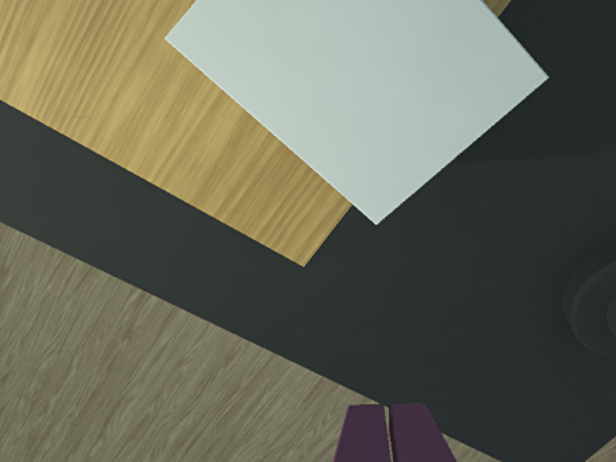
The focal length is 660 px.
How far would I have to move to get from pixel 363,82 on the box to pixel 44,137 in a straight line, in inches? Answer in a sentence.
The distance from pixel 363,82 on the box to pixel 44,137 is 8.5 inches.
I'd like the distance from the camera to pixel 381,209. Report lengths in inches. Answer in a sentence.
Seen from the camera, pixel 381,209 lies at a depth of 13.7 inches.
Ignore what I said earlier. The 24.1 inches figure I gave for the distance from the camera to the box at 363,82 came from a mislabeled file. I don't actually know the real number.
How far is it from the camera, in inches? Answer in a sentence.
The distance from the camera to the box at 363,82 is 12.3 inches.
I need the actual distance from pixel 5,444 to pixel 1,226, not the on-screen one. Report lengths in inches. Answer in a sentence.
The distance from pixel 5,444 to pixel 1,226 is 25.9 inches.
